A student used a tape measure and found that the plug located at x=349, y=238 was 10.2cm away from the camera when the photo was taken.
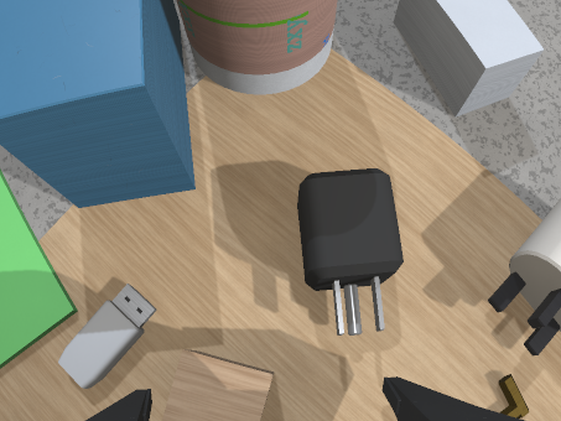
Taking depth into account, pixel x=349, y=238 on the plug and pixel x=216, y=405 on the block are 4.5cm apart.
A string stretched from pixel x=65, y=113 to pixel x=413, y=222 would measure 9.1cm.
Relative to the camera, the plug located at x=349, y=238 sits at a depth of 10.2cm.
